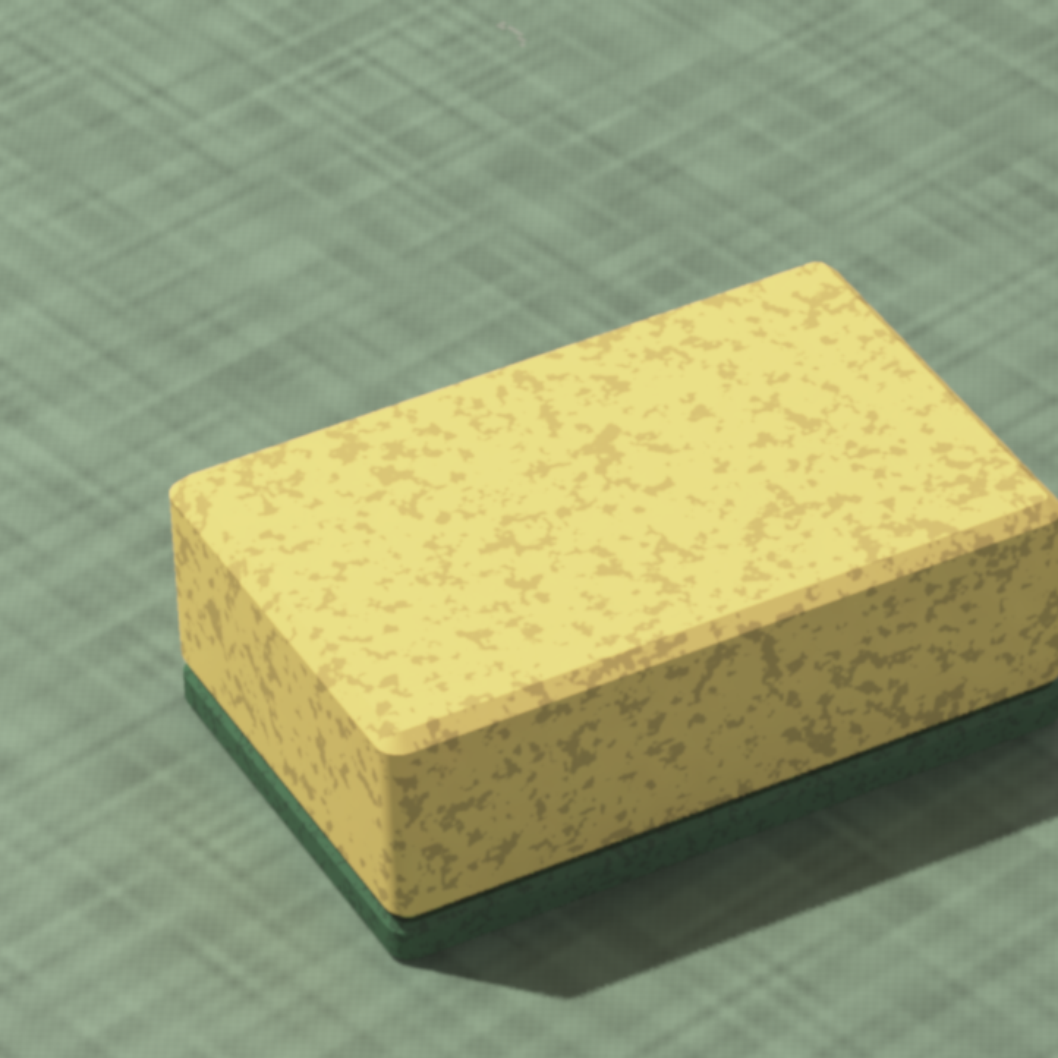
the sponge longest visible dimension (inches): 4.1
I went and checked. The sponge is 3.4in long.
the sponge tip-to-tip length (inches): 3.4
